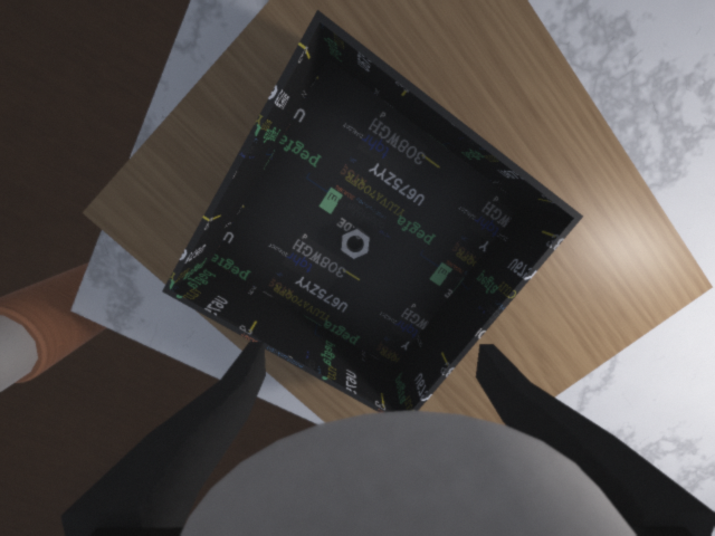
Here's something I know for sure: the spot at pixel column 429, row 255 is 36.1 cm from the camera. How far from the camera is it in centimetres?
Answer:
36.1
